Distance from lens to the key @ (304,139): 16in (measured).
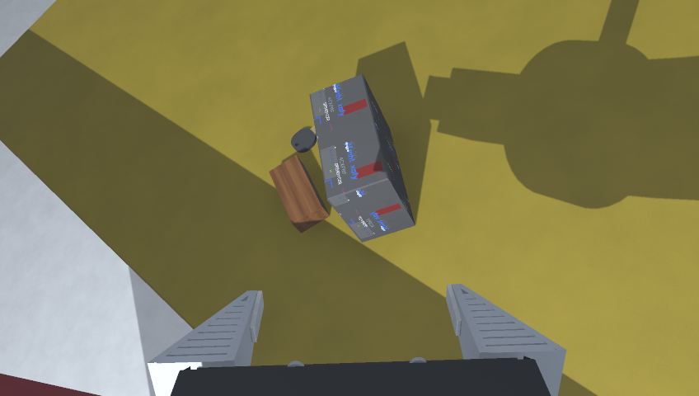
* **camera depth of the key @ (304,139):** 16in
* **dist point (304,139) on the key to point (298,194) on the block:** 2in
